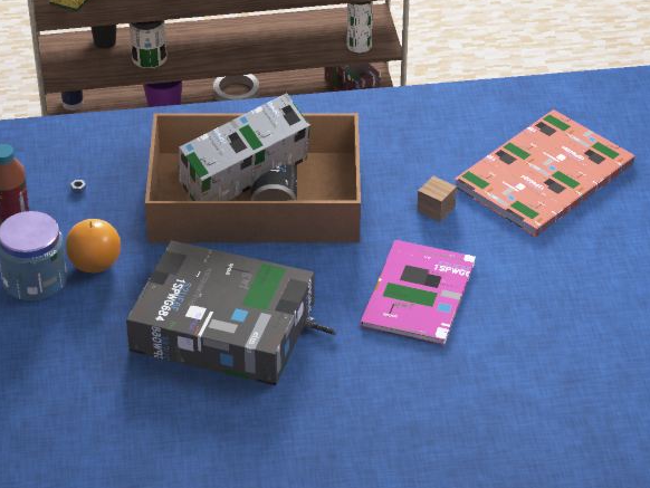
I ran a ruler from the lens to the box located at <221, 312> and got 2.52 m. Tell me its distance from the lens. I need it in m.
2.52

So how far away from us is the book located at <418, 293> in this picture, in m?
2.62

